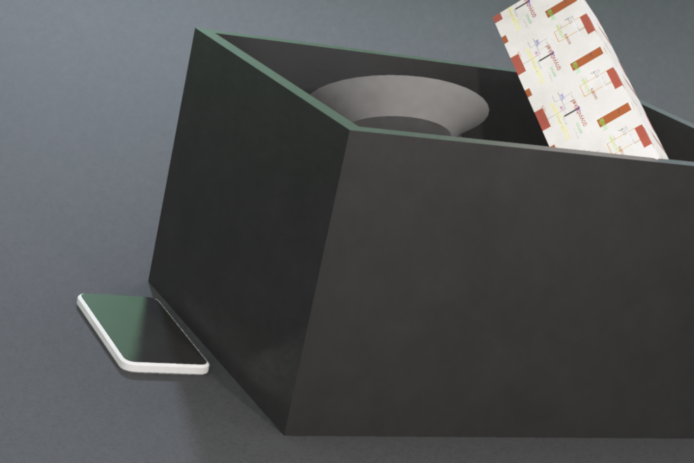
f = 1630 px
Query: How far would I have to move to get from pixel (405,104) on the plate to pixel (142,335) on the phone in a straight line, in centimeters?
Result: My estimate is 26.8 cm.
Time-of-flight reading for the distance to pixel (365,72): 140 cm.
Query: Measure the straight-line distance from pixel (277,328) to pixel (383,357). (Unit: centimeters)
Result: It comes to 7.8 cm.
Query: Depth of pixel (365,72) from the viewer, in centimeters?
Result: The camera is 140 cm from pixel (365,72).
